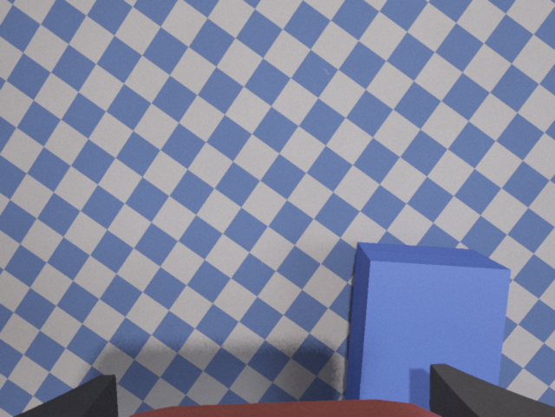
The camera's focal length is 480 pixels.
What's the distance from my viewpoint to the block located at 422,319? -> 16.7 cm
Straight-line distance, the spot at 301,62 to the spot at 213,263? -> 9.1 cm
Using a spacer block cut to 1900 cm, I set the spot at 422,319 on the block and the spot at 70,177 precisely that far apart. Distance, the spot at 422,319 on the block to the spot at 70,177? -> Roughly 15.1 cm. The 1900 cm figure must have the wrong number or unit.
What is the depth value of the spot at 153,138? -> 20 cm
